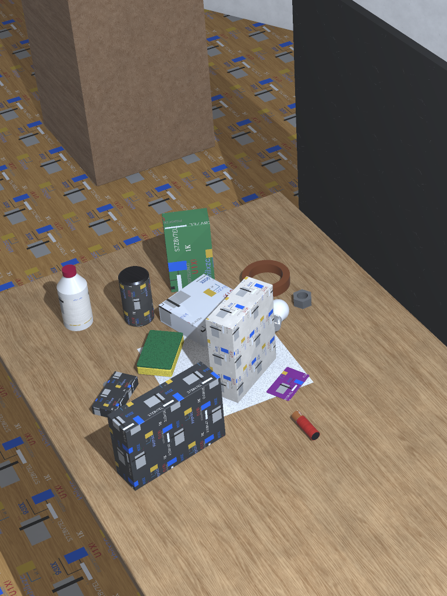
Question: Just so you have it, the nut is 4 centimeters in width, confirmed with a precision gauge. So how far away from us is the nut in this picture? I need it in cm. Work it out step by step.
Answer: Real span = 4.0 cm (given)
Edge pixels: (293, 299), (311, 299)
Apparent span = 311 - 293 = 18 px
Focal length ≈ 1200 px
Depth = focal length × real span / apparent span = 1200 × 4.0 / 18 = 266.7 cm
